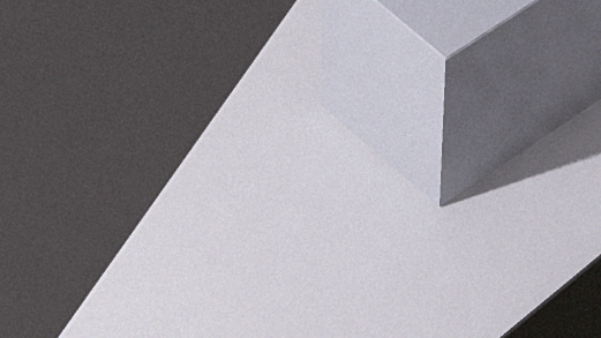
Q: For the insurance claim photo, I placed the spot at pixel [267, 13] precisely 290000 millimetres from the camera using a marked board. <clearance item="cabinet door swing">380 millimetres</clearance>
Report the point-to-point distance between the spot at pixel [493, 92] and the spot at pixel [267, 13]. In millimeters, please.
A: 1098 millimetres
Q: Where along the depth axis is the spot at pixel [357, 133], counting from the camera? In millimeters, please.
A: 916 millimetres
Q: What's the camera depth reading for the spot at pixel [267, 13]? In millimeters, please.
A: I think there's been a mix-up: it looks like 1976 millimetres, not 290000 millimetres.
